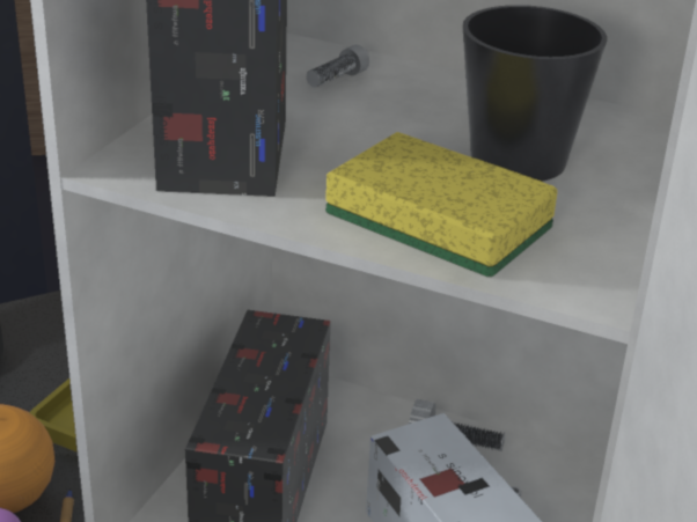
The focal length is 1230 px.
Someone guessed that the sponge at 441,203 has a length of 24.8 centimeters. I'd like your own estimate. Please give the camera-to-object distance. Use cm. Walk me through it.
True size ≈ 11.4 cm
Endpoints: (337, 167), (539, 238)
Apparent size = sqrt((539 - 337)^2 + (238 - 167)^2) = 214 px
Distance = focal length * true size / apparent size = 1230 * 11.4 / 214 = 65.5 cm
